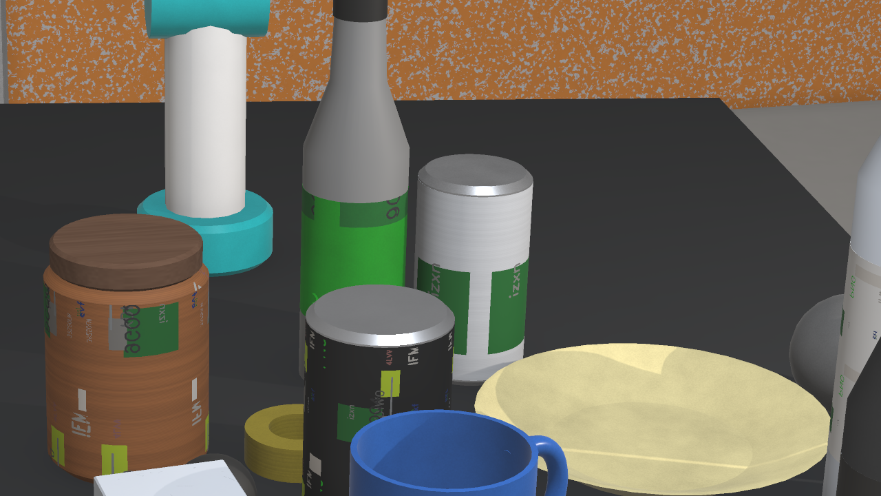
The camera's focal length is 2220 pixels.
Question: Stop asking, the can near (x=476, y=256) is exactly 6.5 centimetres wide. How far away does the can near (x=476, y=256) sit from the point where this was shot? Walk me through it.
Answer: Physical size = 6.5 cm (your figure)
Endpoints: (414, 266), (527, 273)
Size in the image = sqrt((527 - 414)^2 + (273 - 266)^2) = 113 px
Depth = focal length * physical size / size in the image = 2220 * 6.5 / 113 = 127.7 cm
